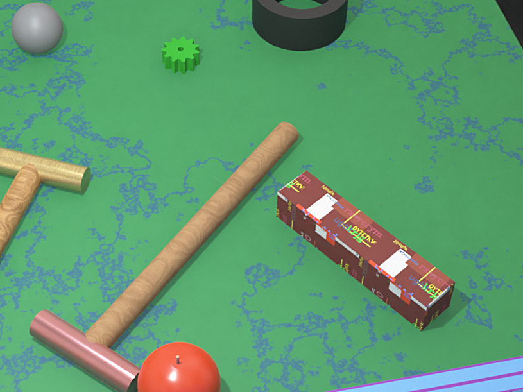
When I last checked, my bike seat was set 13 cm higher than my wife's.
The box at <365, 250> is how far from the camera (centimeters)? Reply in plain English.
It's 103.2 centimeters away.
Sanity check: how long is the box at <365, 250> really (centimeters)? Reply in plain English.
Estimated 18.9 centimeters.
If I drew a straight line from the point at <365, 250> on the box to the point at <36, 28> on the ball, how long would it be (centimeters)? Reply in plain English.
I get 44.6 centimeters.
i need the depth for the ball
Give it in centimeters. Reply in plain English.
Approximately 122.6 centimeters.
